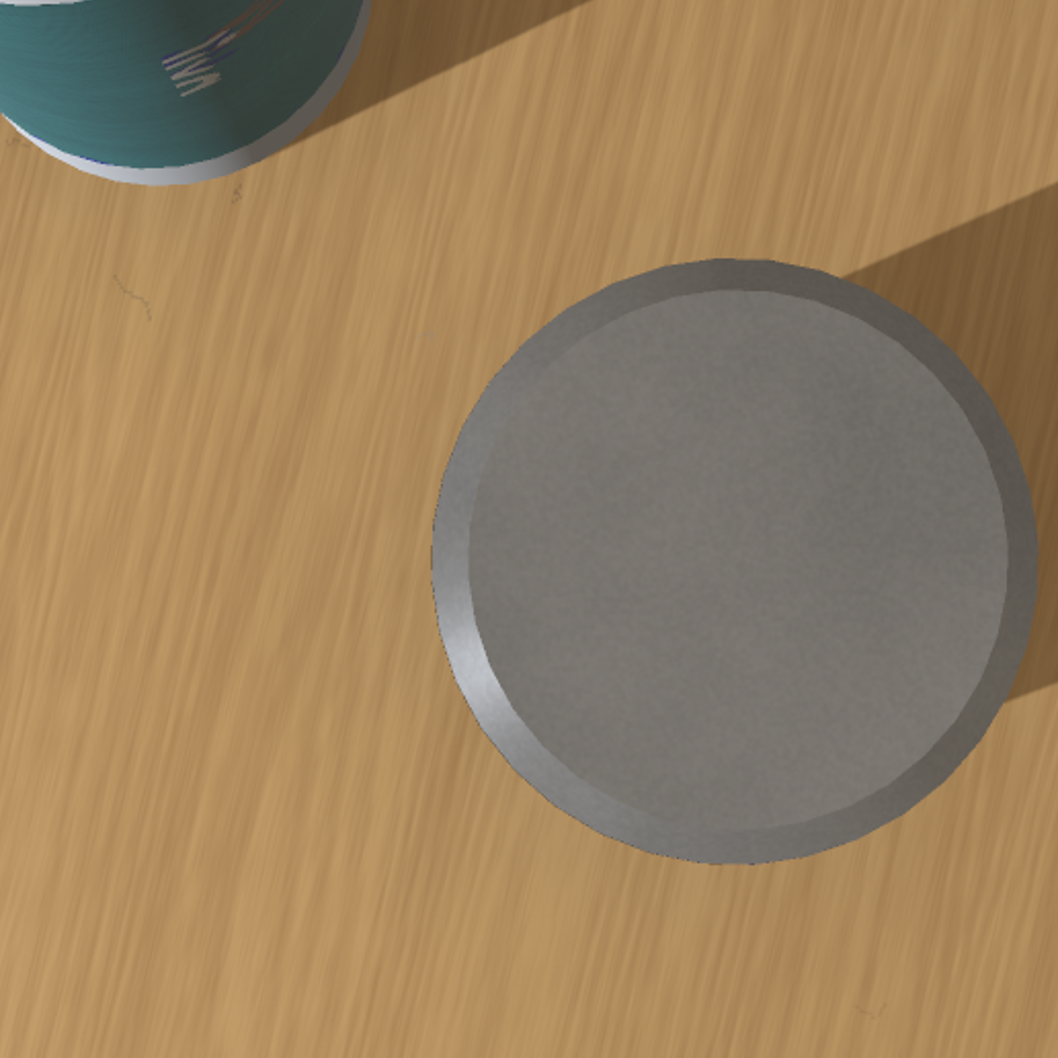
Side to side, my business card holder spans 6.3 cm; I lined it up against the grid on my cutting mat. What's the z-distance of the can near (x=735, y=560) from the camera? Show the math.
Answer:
Physical size: about 6.5 cm
Opposite edges: (433, 561), (1036, 561)
Size in pixels = 1036 - 433 = 603 px
Focal length: about 2870 px
Depth = focal length * physical size / size in pixels = 2870 * 6.5 / 603 = 30.9 cm
